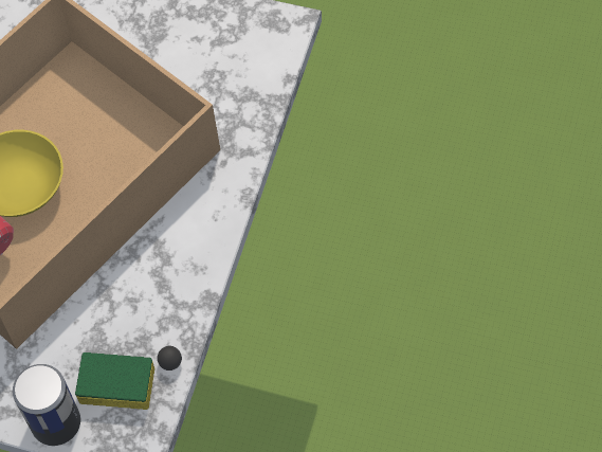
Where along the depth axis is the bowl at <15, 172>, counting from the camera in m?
2.22
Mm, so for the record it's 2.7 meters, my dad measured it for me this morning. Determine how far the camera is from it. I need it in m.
2.7
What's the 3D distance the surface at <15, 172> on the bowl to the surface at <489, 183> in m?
1.46
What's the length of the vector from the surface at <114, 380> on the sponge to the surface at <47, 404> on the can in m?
0.16
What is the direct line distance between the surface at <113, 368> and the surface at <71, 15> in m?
0.64
